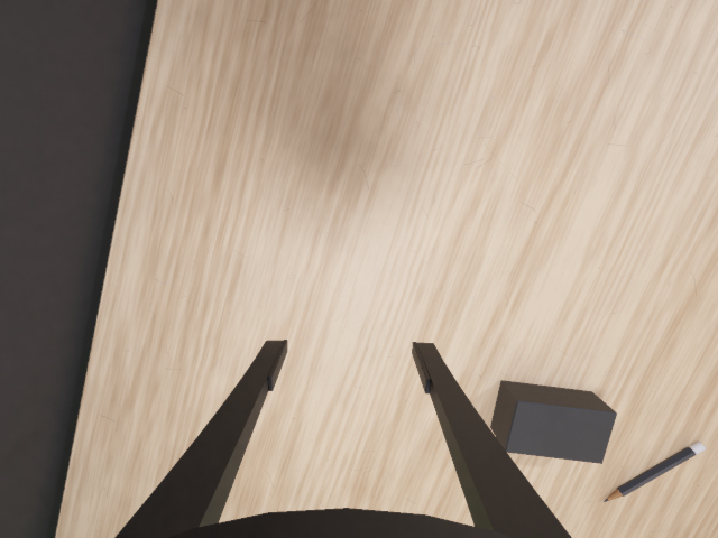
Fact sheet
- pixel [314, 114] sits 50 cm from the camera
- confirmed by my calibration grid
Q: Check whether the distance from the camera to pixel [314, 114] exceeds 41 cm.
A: yes
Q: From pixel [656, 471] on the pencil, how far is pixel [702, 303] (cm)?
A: 26 cm
